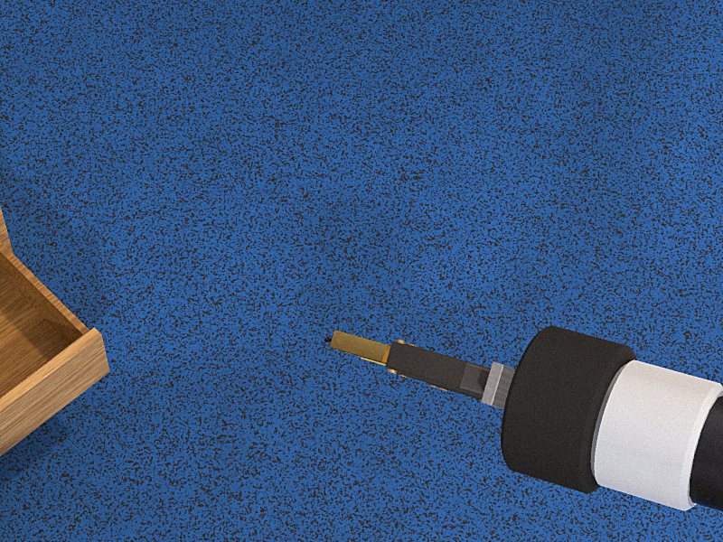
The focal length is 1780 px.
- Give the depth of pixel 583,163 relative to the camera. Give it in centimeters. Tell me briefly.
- In camera coordinates, pixel 583,163 has a depth of 215.2 centimeters.
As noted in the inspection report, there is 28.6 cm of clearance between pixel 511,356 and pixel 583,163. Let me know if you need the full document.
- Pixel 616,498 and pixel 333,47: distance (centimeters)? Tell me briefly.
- The direct distance between pixel 616,498 and pixel 333,47 works out to 69 centimeters.
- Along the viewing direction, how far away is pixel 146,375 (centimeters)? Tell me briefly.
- In camera coordinates, pixel 146,375 has a depth of 198.7 centimeters.
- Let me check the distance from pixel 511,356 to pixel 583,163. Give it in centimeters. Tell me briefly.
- The 3D distance between pixel 511,356 and pixel 583,163 comes to 28.6 centimeters.
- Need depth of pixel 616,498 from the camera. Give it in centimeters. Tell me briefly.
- In camera coordinates, pixel 616,498 has a depth of 191.6 centimeters.
